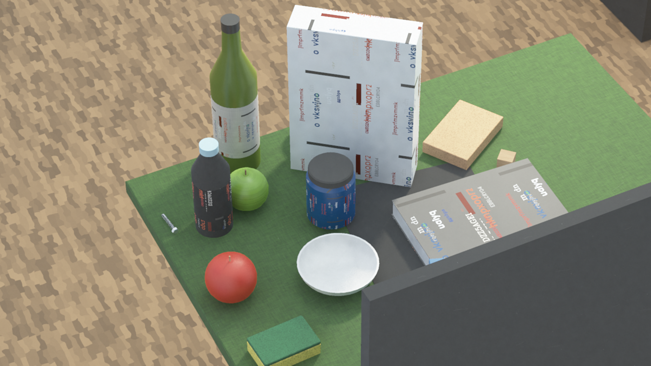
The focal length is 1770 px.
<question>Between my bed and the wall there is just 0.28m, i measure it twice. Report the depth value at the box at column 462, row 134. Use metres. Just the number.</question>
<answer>2.97</answer>
